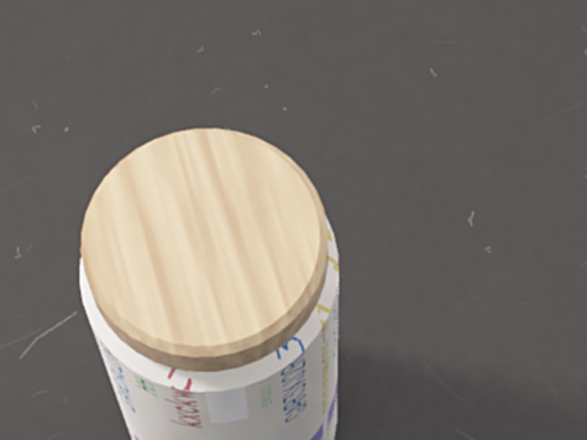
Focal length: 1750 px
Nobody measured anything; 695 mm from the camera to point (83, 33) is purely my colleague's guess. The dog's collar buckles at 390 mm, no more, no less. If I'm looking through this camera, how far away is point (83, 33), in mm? 611 mm
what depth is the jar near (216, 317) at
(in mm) 408 mm
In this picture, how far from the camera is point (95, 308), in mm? 428 mm
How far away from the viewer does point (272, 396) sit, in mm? 438 mm
